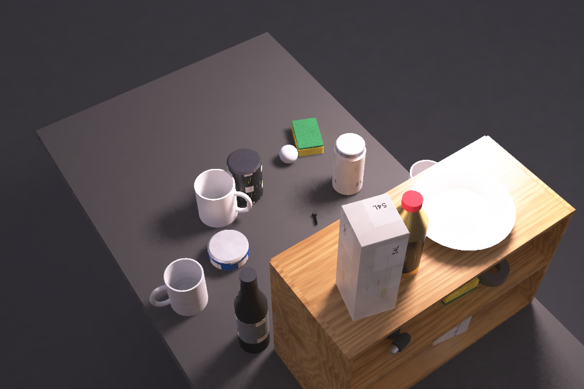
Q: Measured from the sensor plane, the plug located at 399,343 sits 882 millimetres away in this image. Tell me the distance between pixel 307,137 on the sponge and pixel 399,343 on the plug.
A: 458 millimetres.
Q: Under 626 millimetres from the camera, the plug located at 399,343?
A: No.
